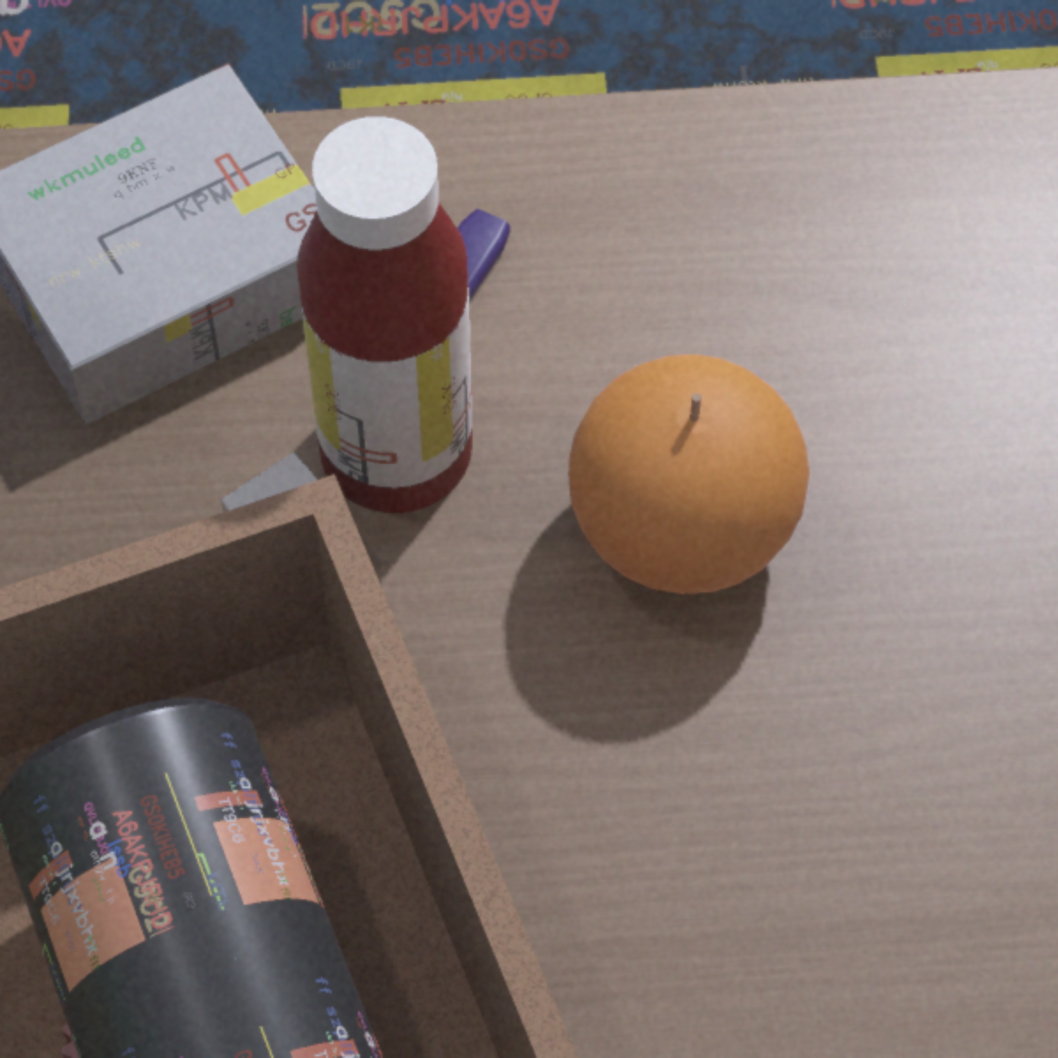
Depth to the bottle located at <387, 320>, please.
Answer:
27.1 inches
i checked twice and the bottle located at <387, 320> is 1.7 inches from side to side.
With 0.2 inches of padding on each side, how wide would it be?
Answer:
2.1 inches
